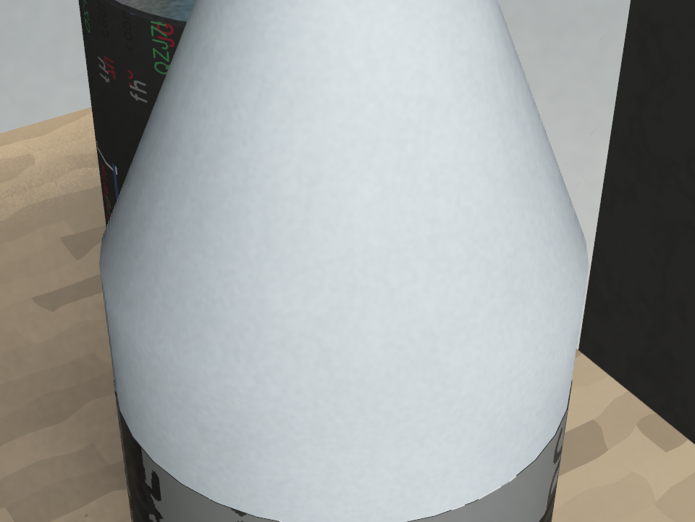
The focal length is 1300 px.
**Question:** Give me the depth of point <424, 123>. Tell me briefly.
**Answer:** About 121 mm.

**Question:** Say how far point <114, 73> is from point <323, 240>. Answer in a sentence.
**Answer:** I get 107 mm.

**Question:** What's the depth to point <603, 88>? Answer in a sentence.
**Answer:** It's roughly 1930 mm from the lens.

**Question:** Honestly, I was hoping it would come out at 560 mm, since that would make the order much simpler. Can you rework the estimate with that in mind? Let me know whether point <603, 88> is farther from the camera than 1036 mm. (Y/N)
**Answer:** Y

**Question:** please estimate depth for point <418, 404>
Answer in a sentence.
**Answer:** Its depth is about 128 mm.

